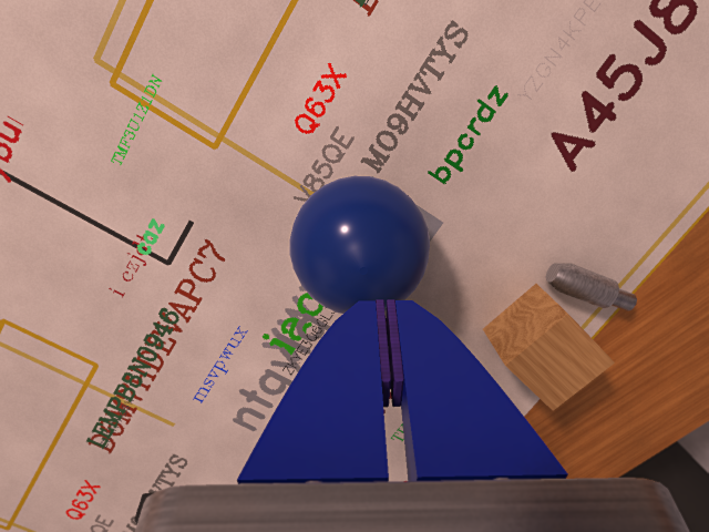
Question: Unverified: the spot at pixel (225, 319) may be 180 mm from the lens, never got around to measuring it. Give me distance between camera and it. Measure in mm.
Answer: 237 mm.

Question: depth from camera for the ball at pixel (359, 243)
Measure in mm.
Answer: The camera is 169 mm from the ball at pixel (359, 243).

